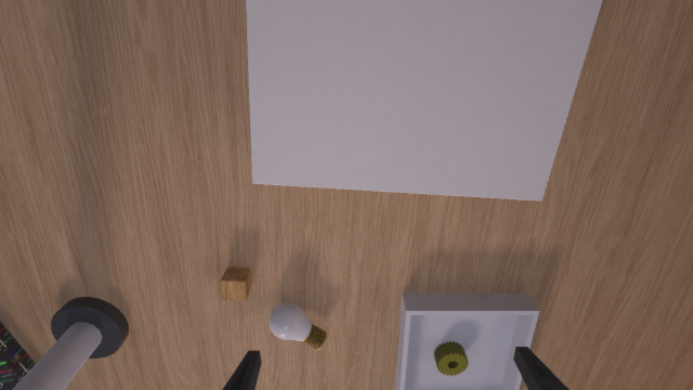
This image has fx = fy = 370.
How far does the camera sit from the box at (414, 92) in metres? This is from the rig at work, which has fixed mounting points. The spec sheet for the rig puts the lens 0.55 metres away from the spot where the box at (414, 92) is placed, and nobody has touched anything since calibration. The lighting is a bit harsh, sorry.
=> 0.55 metres
